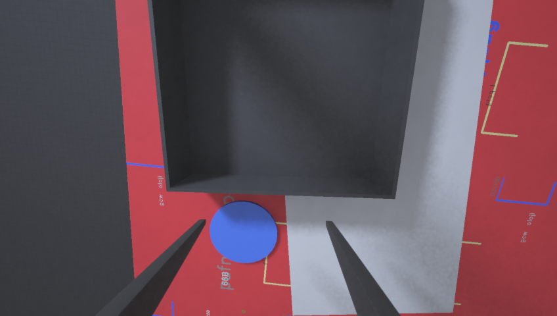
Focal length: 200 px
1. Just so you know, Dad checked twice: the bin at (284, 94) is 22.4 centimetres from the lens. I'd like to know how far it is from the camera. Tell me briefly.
22.4 centimetres.
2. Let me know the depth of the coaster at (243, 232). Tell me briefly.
It's 26.1 centimetres away.
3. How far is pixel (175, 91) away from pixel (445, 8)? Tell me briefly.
I get 28.3 centimetres.
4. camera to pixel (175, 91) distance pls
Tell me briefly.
20.5 centimetres from the camera.
